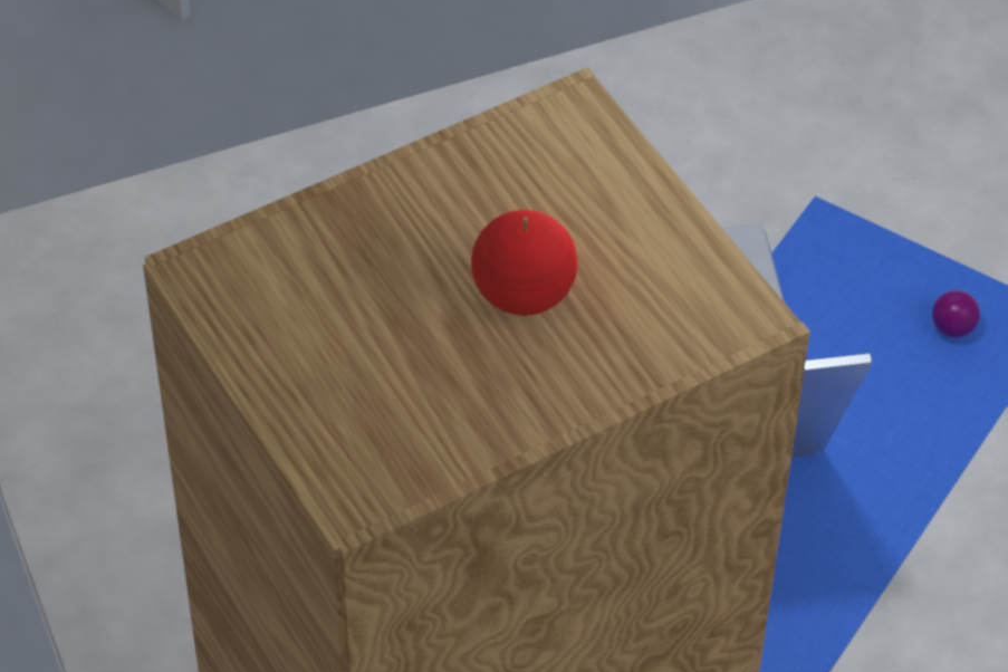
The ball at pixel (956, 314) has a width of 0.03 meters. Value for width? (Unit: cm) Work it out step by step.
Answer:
Actual span = 3.0 cm (as stated)
There's nothing to calculate: the width is 3.0 cm.
